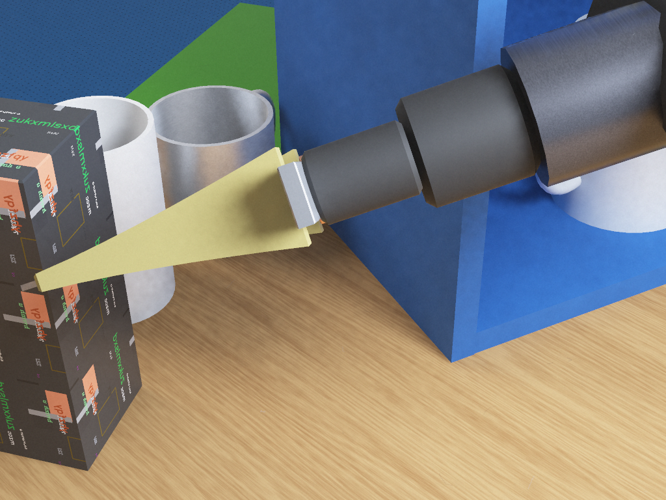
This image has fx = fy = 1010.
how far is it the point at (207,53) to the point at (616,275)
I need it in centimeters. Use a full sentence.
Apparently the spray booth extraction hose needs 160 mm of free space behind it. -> The point at (207,53) and the point at (616,275) are 43.9 centimetres apart.
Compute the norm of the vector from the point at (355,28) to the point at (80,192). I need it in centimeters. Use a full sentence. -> Measured in 3D, the distance from the point at (355,28) to the point at (80,192) is 18.6 centimetres.
